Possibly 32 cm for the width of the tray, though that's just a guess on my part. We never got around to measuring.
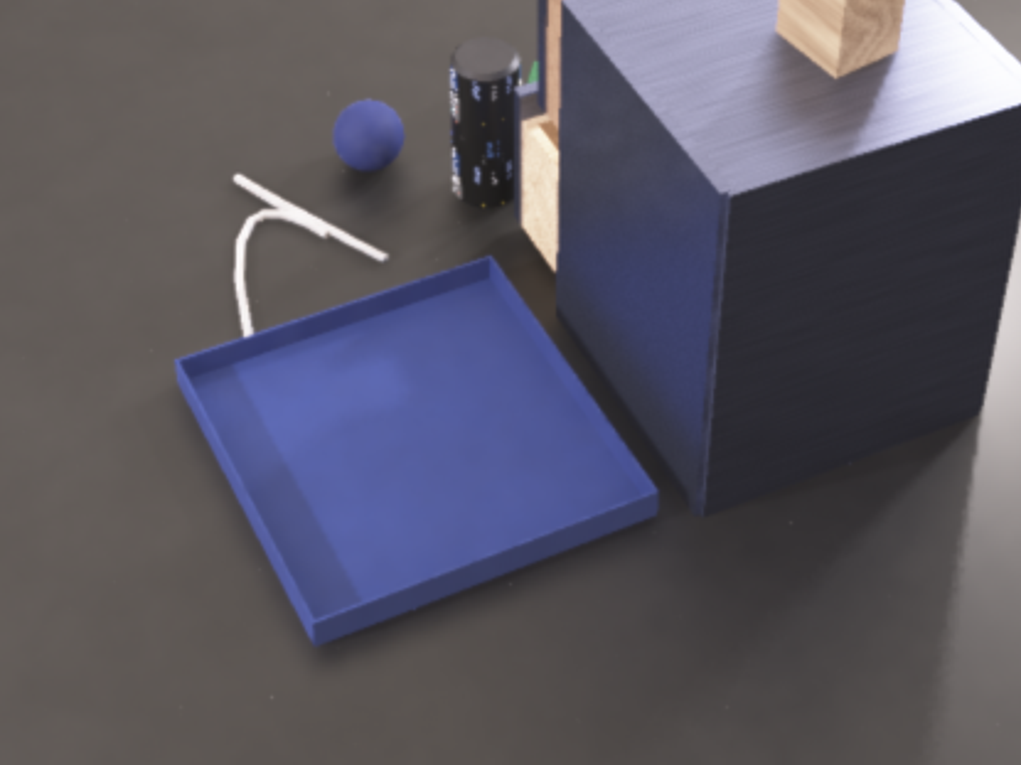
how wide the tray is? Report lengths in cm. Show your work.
Distance ~ 153.4 cm
Opposite edges: (241, 505), (574, 376)
Apparent size = sqrt((574 - 241)**2 + (505 - 376)**2) = 357 px
Focal length ~ 2210 px
True size = distance * apparent size / focal length = 153.4 * 357 / 2210 = 24.8 cm
